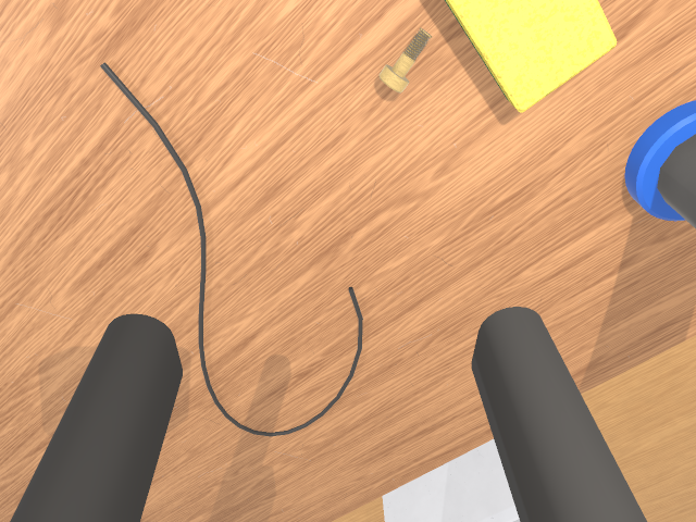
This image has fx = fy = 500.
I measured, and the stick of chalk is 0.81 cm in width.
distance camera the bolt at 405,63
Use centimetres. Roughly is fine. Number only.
32
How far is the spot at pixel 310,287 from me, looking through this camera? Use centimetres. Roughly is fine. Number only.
44
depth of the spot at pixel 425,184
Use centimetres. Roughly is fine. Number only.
38
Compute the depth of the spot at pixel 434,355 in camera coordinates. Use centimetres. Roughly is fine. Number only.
49
